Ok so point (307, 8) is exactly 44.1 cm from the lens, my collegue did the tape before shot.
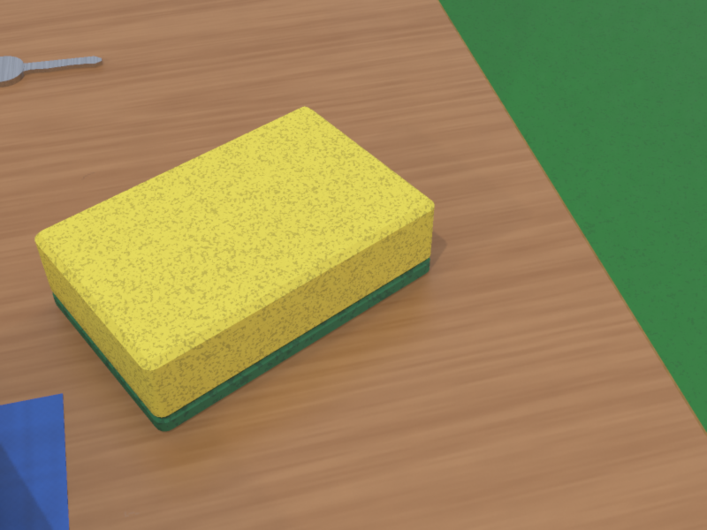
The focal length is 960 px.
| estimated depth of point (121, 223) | 29.4 cm |
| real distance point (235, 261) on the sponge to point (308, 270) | 2.2 cm |
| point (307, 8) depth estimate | 44.1 cm |
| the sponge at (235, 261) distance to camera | 28.2 cm |
